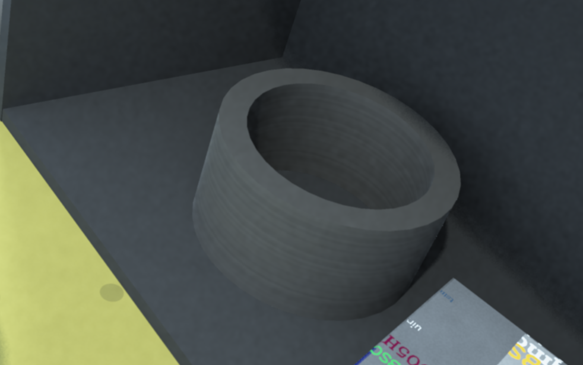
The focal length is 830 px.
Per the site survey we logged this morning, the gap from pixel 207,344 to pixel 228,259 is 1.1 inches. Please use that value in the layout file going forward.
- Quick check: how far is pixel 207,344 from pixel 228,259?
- 1.1 inches
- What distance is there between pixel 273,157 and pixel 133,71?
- 2.5 inches
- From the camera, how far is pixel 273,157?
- 11.3 inches
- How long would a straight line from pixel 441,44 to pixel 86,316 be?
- 5.9 inches
